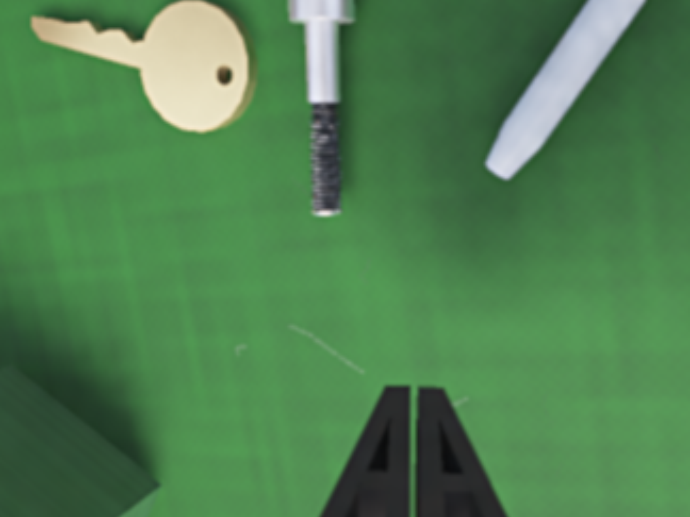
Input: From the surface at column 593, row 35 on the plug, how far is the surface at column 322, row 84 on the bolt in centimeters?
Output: 4.6 cm
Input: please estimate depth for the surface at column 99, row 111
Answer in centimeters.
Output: Roughly 16 cm from the viewpoint.
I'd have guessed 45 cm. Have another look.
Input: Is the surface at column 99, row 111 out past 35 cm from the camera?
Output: no
